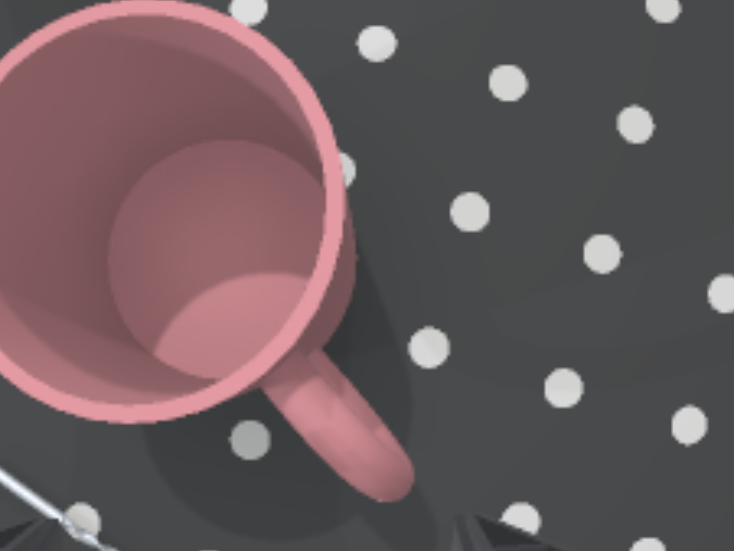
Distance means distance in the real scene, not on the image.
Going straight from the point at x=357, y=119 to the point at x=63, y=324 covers 0.105 metres.
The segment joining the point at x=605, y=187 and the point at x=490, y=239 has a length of 0.037 metres.
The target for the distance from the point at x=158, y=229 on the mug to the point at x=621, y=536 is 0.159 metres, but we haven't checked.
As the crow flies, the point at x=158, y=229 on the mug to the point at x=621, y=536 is 0.158 metres.
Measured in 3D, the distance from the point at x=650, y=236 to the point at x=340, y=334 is 0.093 metres.
